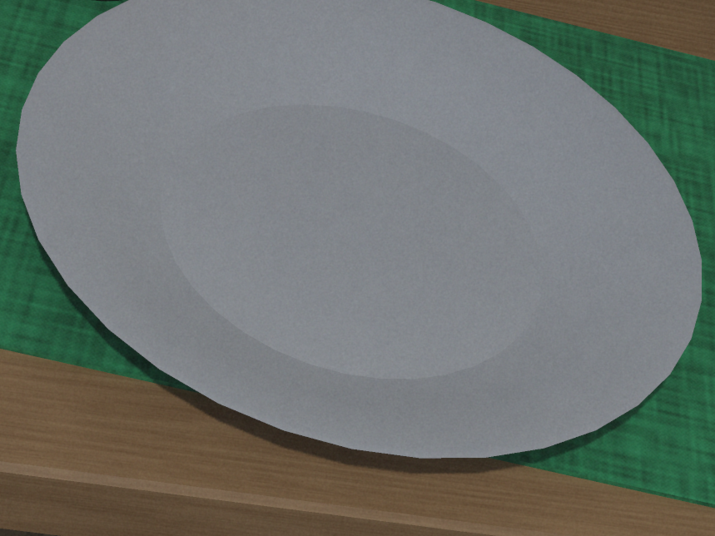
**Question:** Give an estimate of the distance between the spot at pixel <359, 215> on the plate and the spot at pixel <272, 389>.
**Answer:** 0.096 metres

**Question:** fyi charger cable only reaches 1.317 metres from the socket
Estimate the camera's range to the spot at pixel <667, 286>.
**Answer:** 0.599 metres

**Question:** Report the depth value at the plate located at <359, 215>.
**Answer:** 0.612 metres

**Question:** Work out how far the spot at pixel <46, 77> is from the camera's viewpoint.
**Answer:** 0.592 metres

